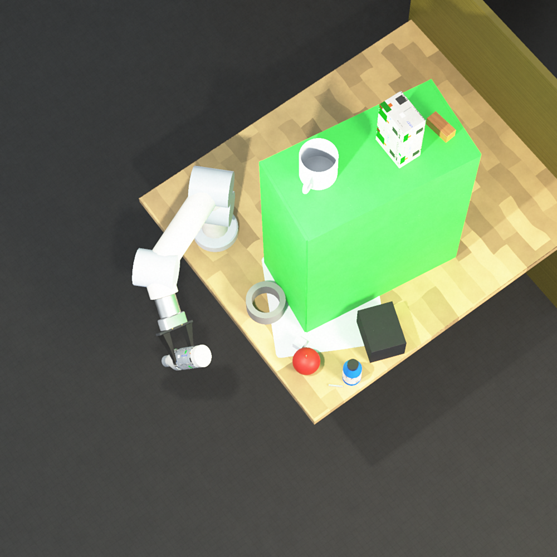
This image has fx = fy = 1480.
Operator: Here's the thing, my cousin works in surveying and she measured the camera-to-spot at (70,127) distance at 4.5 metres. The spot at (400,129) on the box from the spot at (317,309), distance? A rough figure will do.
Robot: 0.6 metres
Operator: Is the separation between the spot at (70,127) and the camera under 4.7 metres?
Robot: yes
